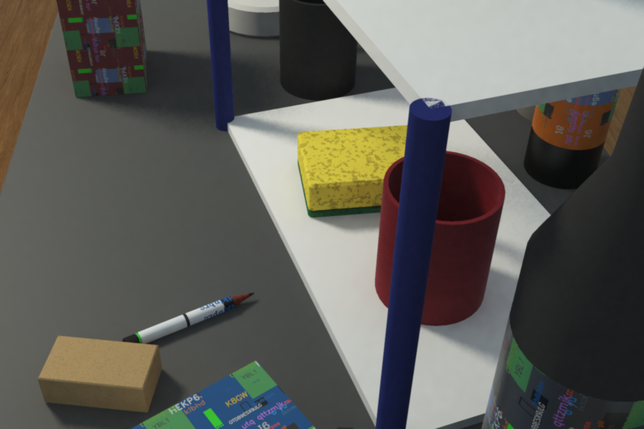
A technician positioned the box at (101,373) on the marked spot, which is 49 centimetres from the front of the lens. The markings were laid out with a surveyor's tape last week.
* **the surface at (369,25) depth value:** 38.3 centimetres
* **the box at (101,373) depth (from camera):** 49 centimetres
